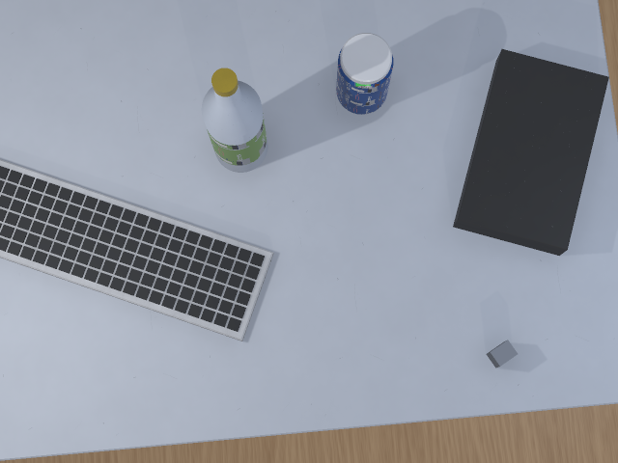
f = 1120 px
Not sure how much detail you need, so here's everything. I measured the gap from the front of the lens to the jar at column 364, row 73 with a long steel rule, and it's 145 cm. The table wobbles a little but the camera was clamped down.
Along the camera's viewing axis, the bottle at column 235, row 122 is 137 cm out.
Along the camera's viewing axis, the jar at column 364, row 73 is 145 cm out.
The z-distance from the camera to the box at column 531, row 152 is 153 cm.
